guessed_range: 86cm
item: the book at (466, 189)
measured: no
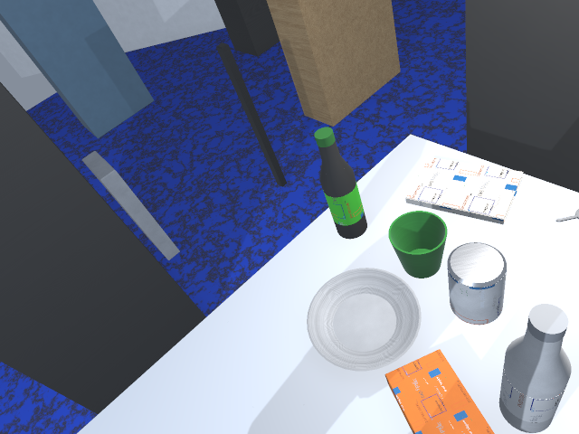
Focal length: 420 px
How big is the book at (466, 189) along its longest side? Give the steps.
Distance from the camera ~ 78.7 cm
Edge pixels: (418, 177), (513, 198)
Size in pixels = sqrt((513 - 418)**2 + (198 - 177)**2) = 97 px
Real size = distance from the camera * size in pixels / focal length = 78.7 * 97 / 420 = 18.2 cm
